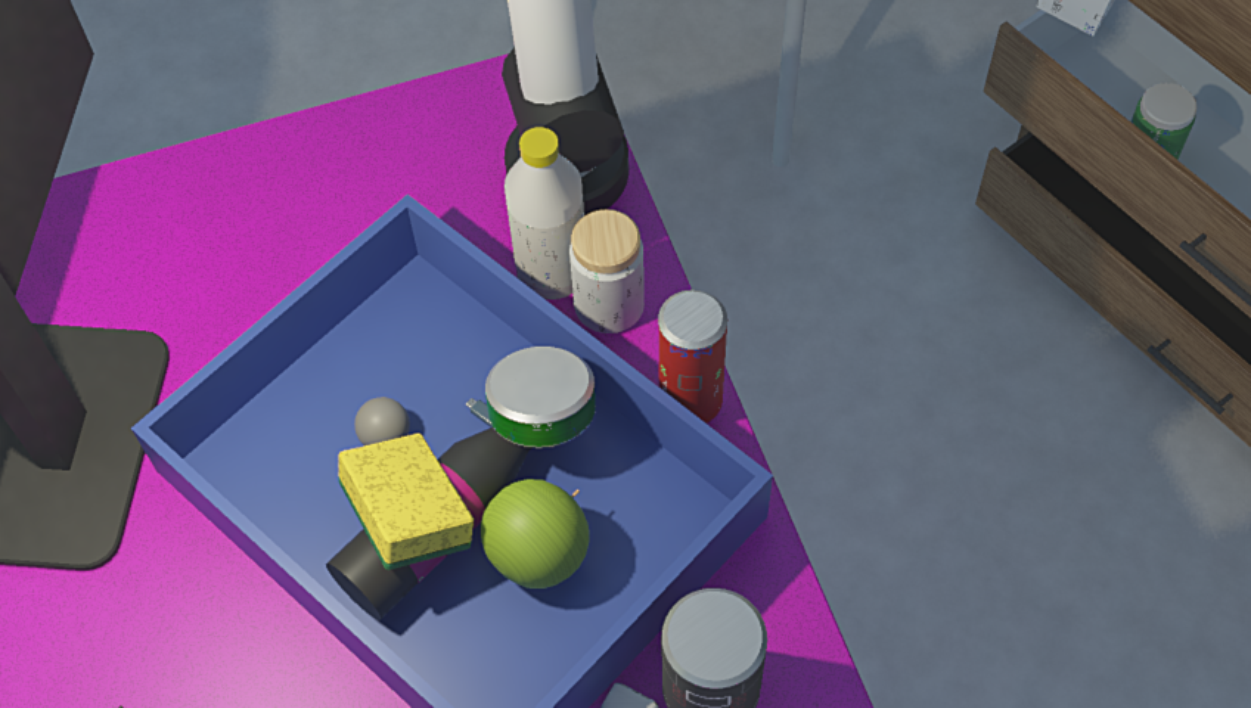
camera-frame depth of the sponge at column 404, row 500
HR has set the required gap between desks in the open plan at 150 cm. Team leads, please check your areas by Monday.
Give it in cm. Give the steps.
Physical size ≈ 7.5 cm
Edge pixels: (362, 523), (447, 476)
Apparent size = √((447 − 362)² + (523 − 476)²) = 97 px
Focal length ≈ 1660 px
Depth = focal length × physical size ÷ apparent size = 1660 × 7.5 ÷ 97 = 128.4 cm
